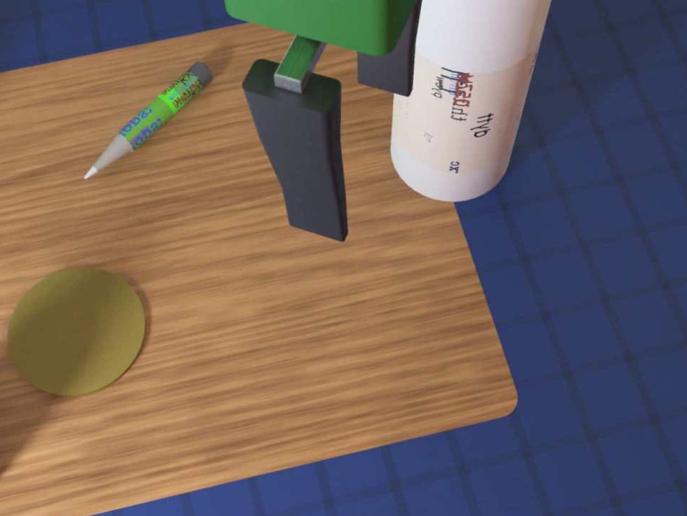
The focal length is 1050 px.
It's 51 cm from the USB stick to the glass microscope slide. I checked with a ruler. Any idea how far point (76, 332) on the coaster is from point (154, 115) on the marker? 17.2 cm
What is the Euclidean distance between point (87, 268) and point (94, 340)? 5.5 cm
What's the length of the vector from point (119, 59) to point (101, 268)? 18.1 cm
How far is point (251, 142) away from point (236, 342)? 15.9 cm
